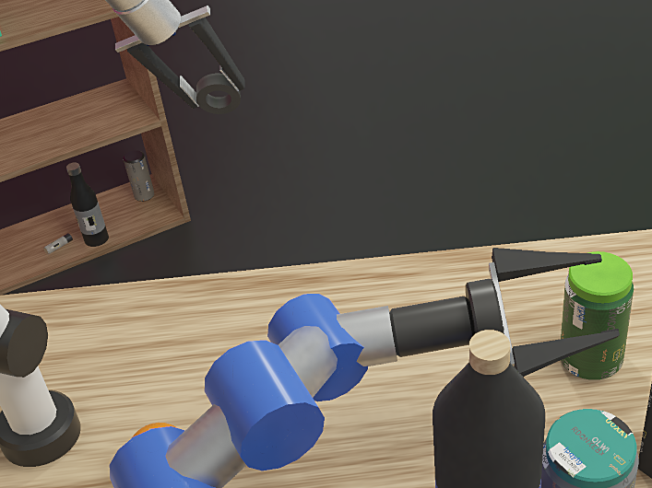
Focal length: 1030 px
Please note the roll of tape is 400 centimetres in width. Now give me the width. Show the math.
400 centimetres can't be right, so I'll go by the picture.
Distance from the camera ≈ 130.9 cm
Edges: (196, 93), (240, 93)
Span in the image = 240 - 196 = 44 px
Actual span = distance from the camera × span in the image / focal length = 130.9 × 44 / 1030 = 5.6 cm
